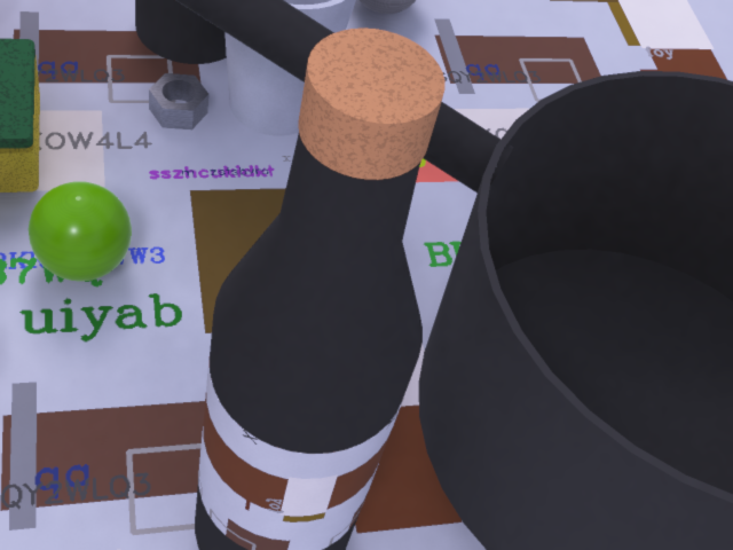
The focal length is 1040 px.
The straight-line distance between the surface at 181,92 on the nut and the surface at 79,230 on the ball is 0.131 meters.
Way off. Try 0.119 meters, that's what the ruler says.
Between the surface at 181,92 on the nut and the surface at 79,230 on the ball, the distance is 0.119 meters.
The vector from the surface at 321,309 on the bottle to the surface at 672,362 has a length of 0.244 meters.
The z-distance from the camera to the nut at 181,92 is 0.48 meters.
